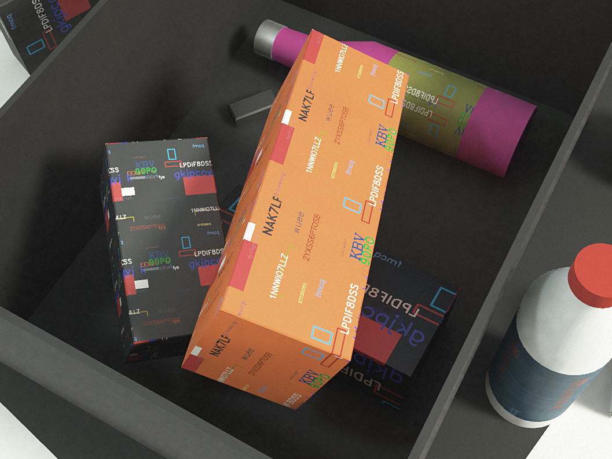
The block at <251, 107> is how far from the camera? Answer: approximately 65.8 centimetres
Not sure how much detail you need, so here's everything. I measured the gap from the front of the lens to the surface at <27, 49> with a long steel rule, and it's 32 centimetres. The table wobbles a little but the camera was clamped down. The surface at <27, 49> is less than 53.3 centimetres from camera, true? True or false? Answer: true
